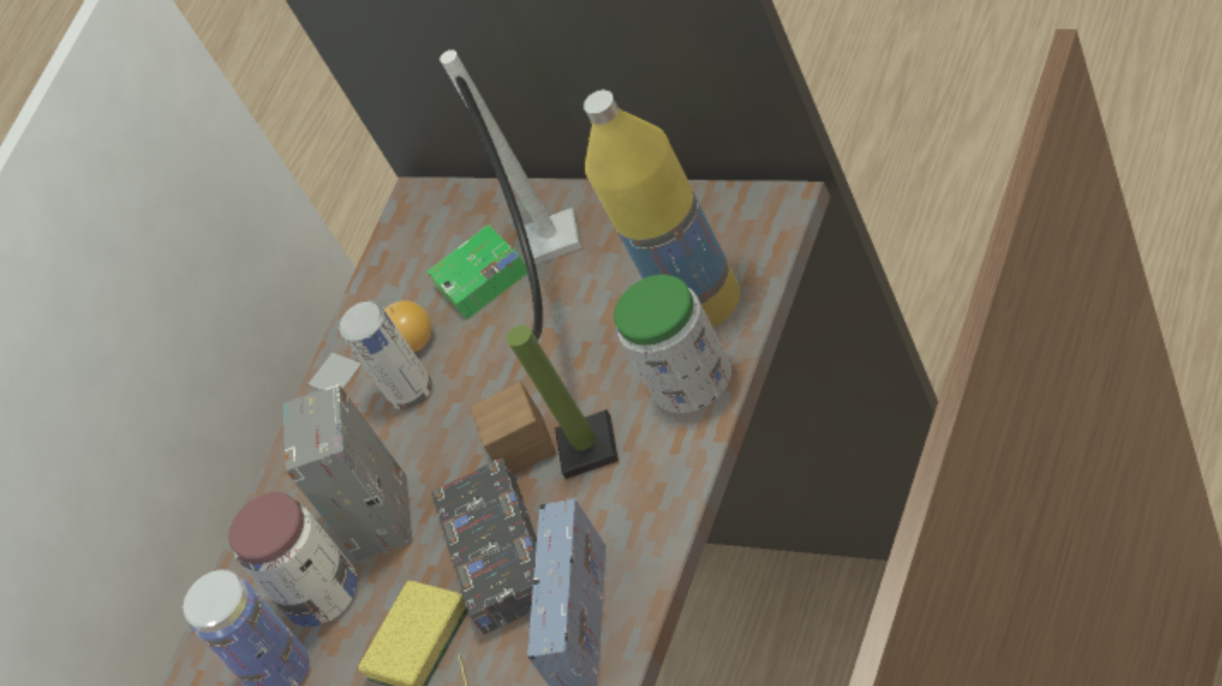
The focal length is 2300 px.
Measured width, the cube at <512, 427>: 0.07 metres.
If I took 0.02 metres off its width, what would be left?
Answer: 0.05 metres
